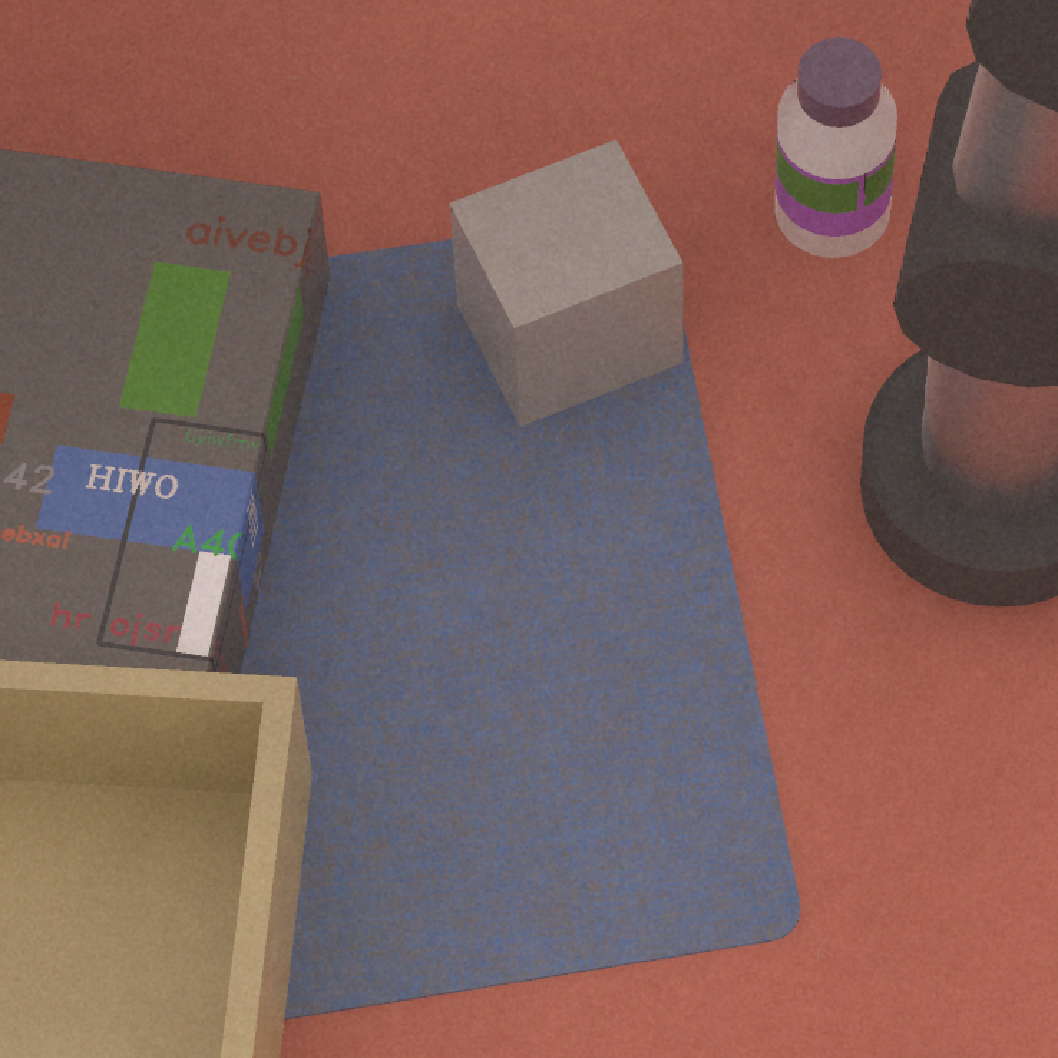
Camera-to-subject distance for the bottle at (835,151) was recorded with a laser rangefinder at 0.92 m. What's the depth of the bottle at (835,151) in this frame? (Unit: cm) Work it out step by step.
Depth: about 92.0 cm (given)
So the depth is 92.0 cm.
